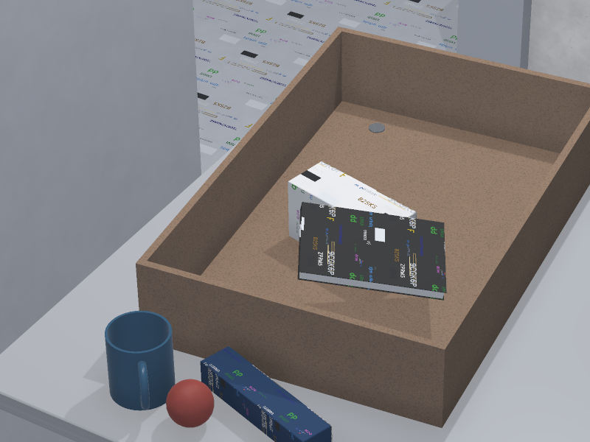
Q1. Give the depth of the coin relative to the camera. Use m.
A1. The distance from the camera to the coin is 3 m.

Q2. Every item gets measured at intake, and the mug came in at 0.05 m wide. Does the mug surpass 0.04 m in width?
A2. Yes.

